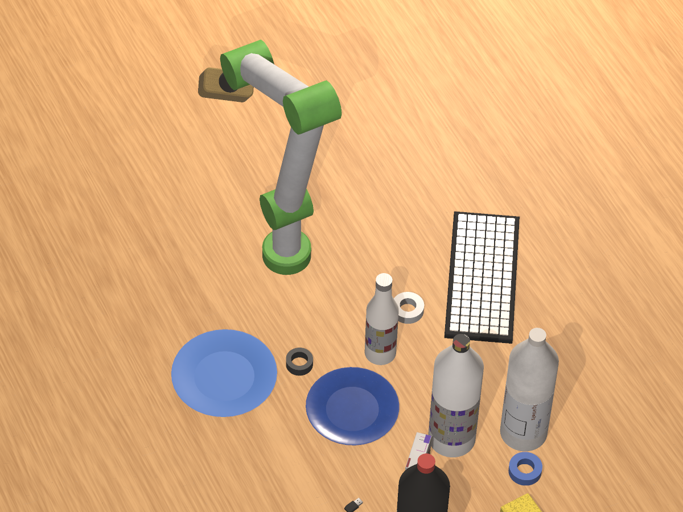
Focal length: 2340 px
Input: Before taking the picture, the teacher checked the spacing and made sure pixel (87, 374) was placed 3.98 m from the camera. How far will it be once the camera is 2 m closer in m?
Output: 1.98 m
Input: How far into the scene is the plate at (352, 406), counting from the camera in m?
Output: 3.95 m
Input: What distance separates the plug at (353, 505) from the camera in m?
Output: 3.83 m
